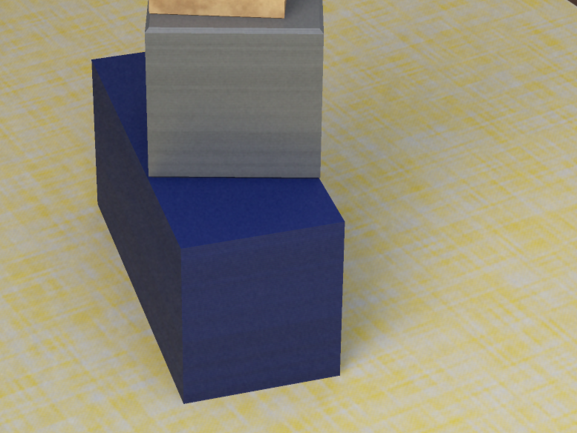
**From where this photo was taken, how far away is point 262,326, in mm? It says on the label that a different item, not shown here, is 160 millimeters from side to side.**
612 millimeters

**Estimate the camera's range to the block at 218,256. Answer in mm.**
595 millimeters

